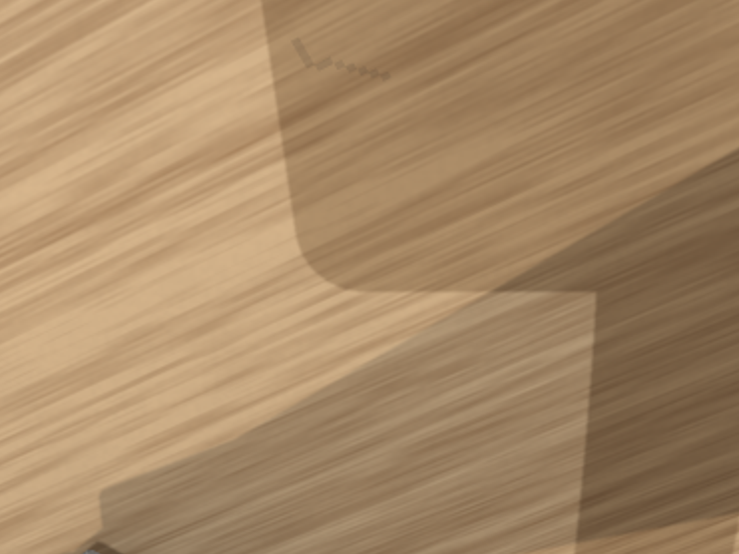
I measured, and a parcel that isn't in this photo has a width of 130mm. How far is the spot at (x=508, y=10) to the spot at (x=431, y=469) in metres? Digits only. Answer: 0.05
